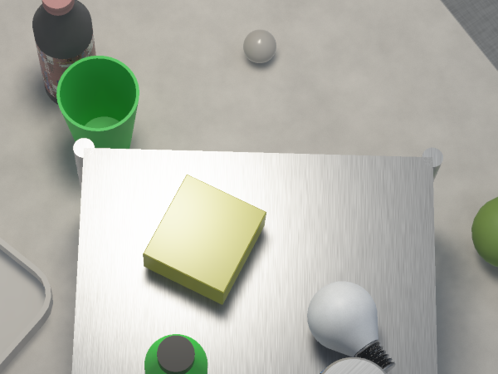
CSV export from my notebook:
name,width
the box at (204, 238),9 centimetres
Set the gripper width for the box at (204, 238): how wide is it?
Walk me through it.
Actual size = 9.0 cm (from the question)
There's nothing to calculate: the width is 9.0 cm.
